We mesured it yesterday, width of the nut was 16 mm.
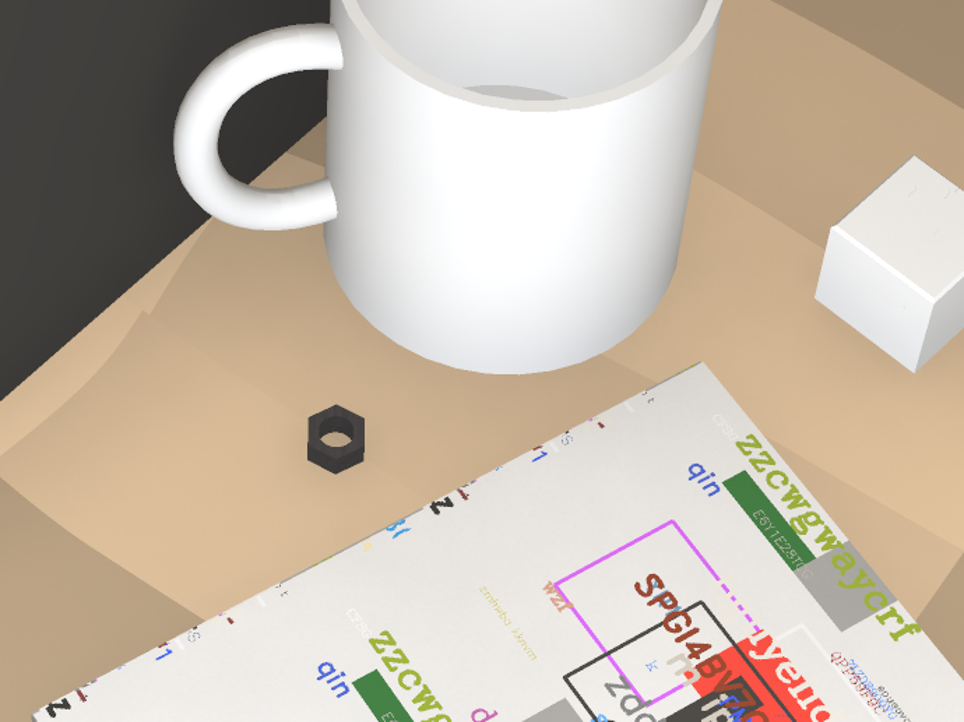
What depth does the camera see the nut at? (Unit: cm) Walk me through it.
Real span = 1.6 cm (your figure)
Opposite edges: (308, 439), (363, 439)
Span in the image = 363 − 308 = 55 px
Focal length ≈ 3510 px
Depth = focal length × real span / span in the image = 3510 × 1.6 / 55 = 102.1 cm
